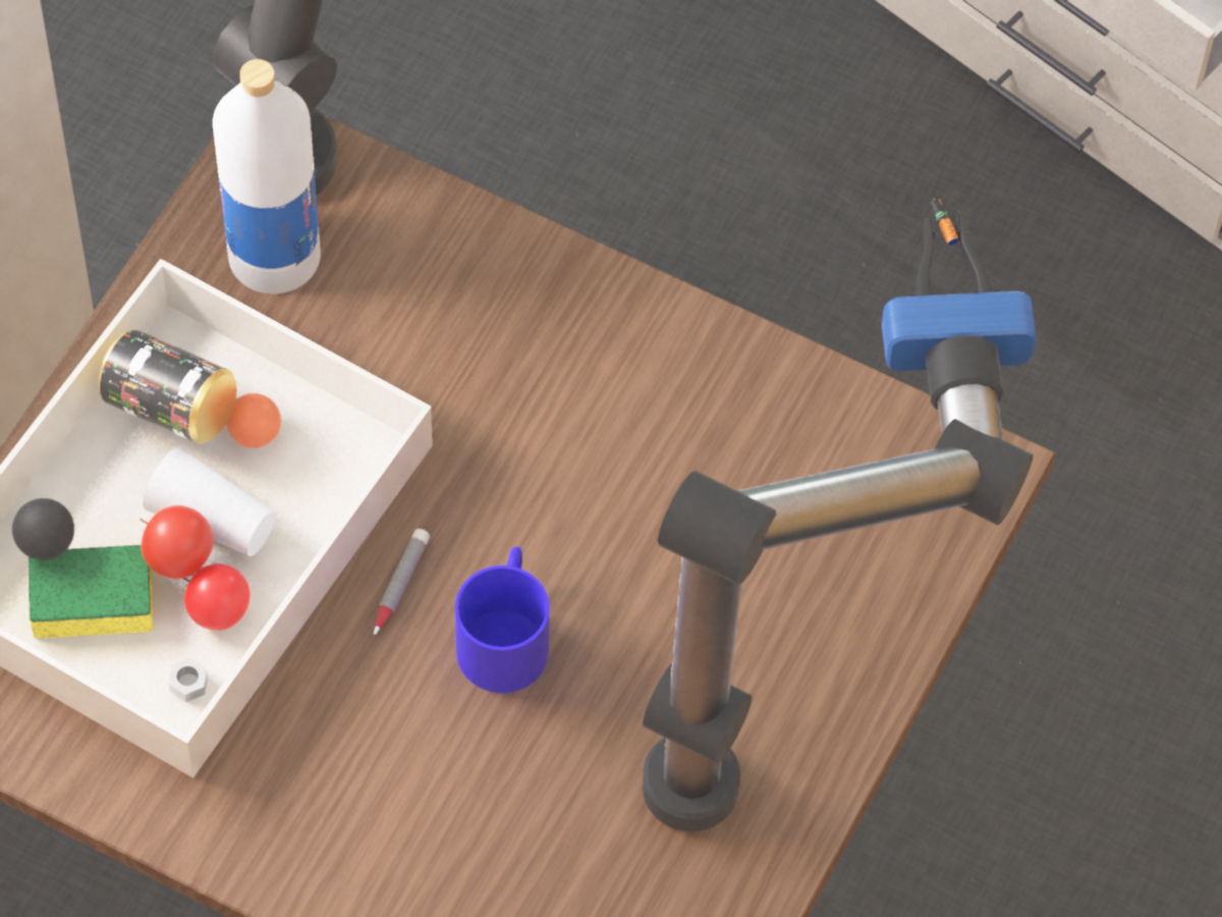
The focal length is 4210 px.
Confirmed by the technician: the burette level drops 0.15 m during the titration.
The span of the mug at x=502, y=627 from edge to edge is 0.08 m.
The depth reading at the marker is 3.86 m.
